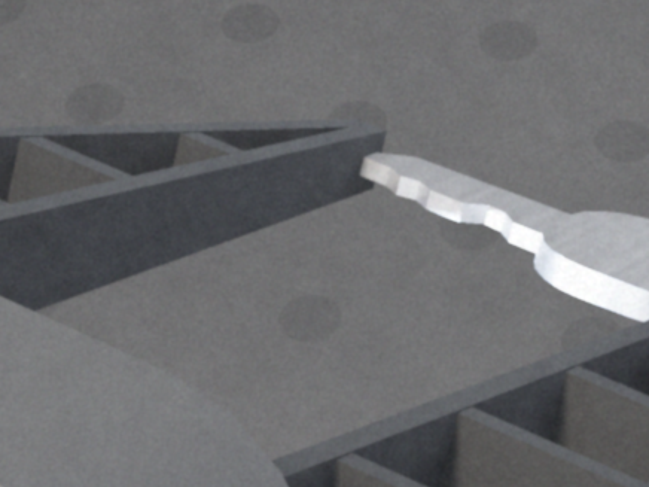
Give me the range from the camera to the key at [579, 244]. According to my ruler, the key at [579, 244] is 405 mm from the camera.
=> 405 mm
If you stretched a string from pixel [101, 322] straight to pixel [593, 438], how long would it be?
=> 513 mm
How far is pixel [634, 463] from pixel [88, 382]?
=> 93 mm
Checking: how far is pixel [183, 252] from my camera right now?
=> 392 mm
